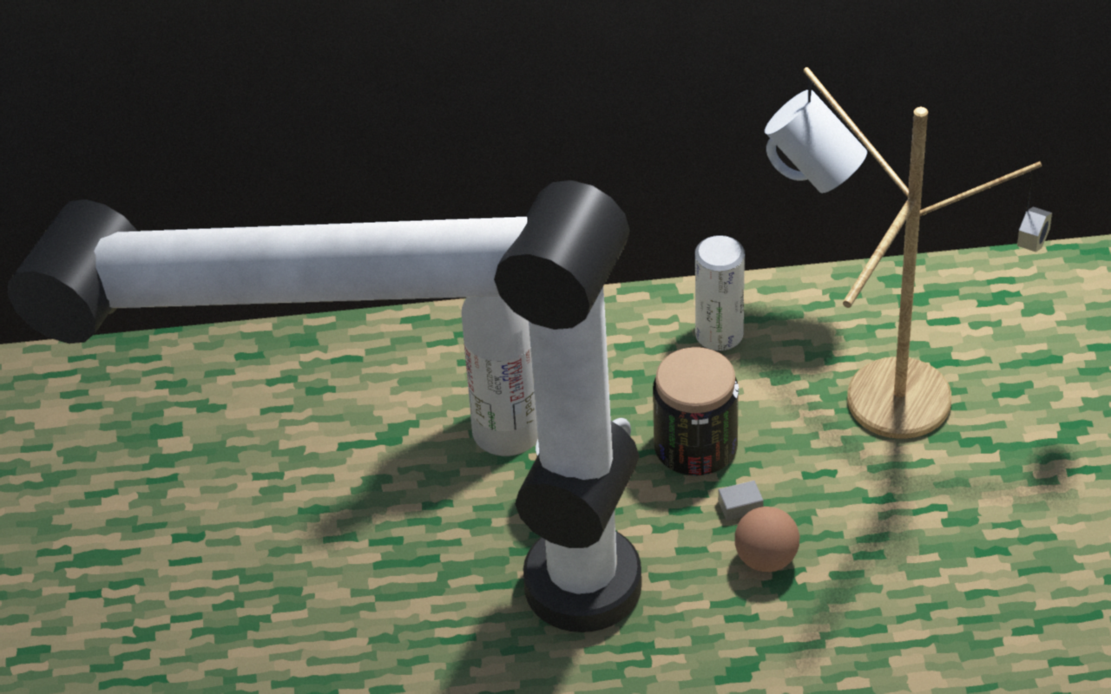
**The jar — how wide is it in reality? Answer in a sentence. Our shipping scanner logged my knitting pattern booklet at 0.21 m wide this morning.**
I'd put it at 0.09 m.

